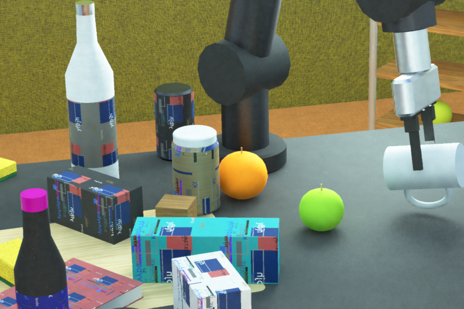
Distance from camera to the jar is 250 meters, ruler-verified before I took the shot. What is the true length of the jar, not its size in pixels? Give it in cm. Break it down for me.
250 meters can't be right, so I'll go by the picture.
Depth ≈ 197.3 cm
Edge pixels: (194, 125), (196, 208)
Span in pixels = √((196 - 194)² + (208 - 125)²) = 83 px
Focal length ≈ 1300 px
Actual span = depth × span in pixels / focal length = 197.3 × 83 / 1300 = 12.6 cm
